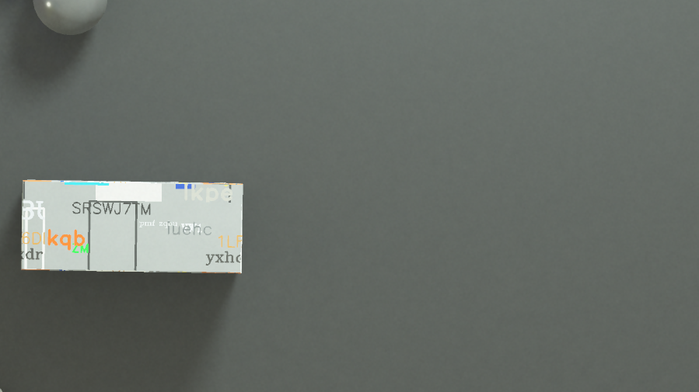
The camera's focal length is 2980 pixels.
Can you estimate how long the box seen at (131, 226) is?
0.17 metres
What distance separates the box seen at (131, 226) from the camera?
2.23 metres
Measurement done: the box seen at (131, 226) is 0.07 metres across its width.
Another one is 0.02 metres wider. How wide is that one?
0.09 metres
